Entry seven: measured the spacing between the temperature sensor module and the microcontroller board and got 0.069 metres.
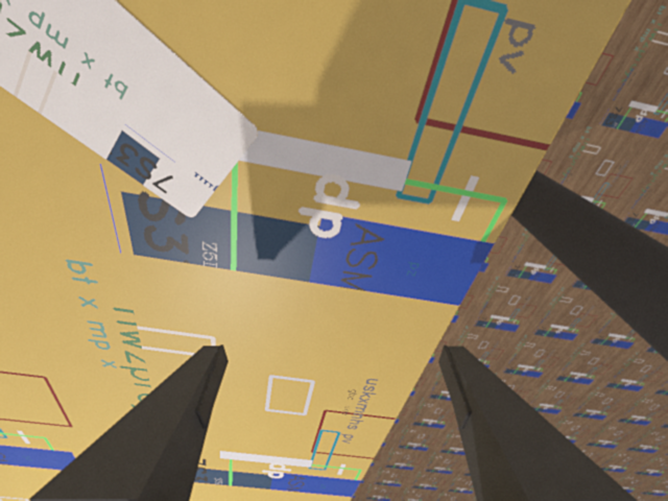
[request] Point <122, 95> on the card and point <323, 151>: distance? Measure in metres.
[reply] Approx. 0.078 metres.
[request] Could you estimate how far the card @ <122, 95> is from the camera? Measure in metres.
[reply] Approx. 0.114 metres.
